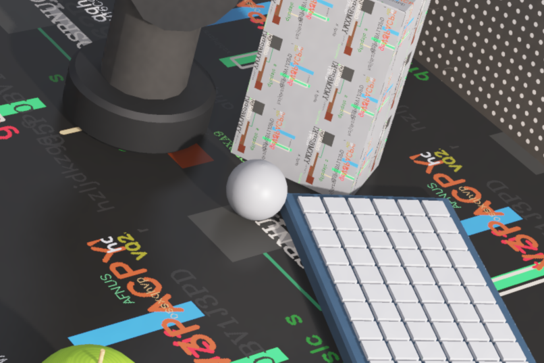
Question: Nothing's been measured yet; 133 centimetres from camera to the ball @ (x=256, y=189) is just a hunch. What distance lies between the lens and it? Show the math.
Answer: Actual span ≈ 4.2 cm
Endpoints: (226, 189), (287, 189)
Span in the image = 287 - 226 = 61 px
Focal length ≈ 2000 px
Depth = focal length · actual span / span in the image = 2000 · 4.2 / 61 = 137.7 cm
